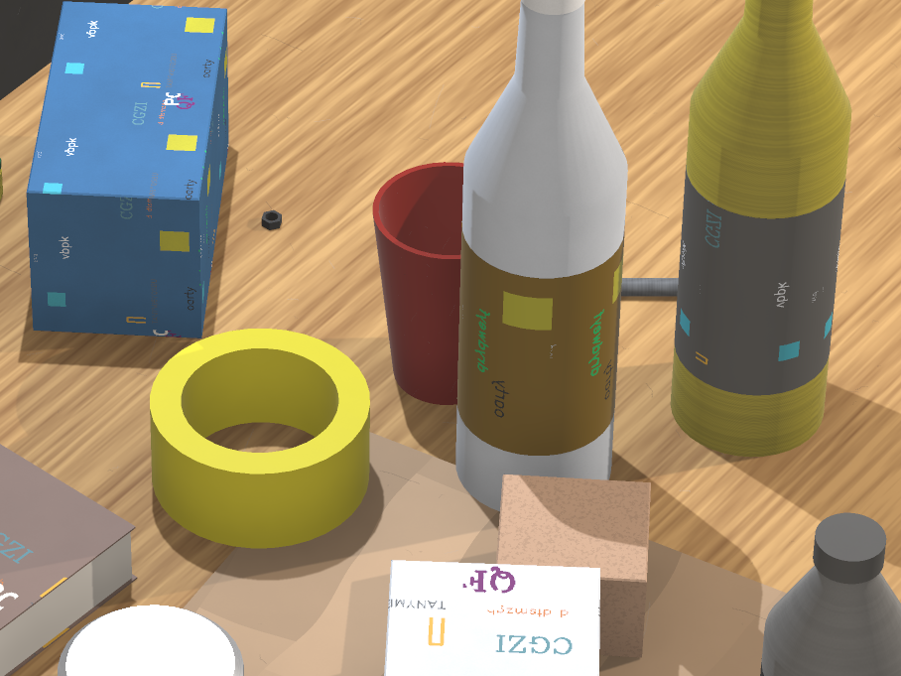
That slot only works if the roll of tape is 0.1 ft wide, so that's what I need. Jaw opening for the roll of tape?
0.3 ft.
